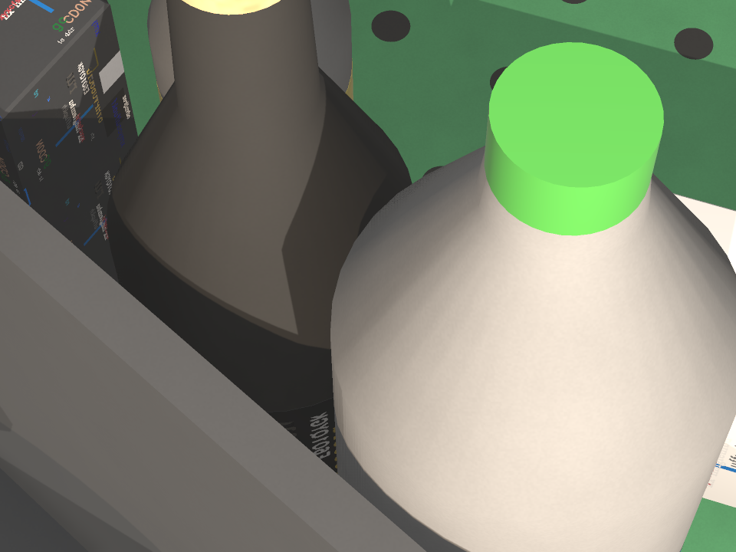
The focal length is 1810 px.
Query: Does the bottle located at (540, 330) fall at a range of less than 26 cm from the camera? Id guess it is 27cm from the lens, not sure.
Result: no
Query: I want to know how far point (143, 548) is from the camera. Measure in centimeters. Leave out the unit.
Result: 52.1
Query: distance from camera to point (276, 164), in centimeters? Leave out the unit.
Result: 39.8
